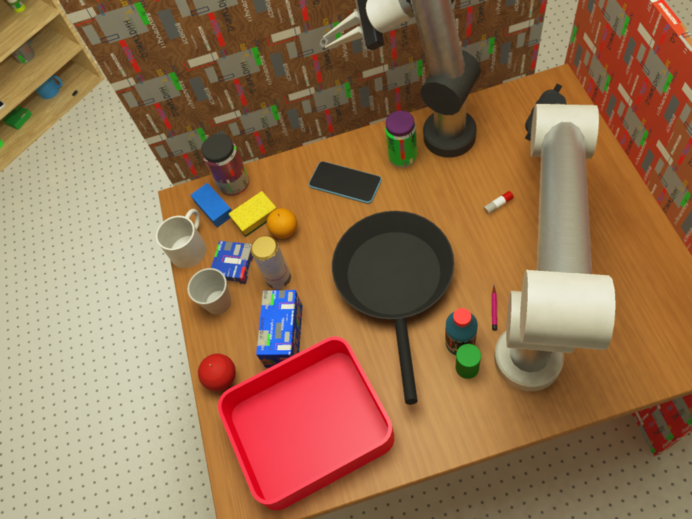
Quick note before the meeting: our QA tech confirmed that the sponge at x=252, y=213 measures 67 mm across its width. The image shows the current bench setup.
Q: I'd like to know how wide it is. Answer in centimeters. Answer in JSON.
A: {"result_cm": 6.7}
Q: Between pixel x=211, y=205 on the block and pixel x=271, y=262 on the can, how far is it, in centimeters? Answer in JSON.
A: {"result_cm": 28.4}
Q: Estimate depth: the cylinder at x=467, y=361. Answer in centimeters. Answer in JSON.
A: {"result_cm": 122.1}
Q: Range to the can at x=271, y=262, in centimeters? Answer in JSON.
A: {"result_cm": 131.5}
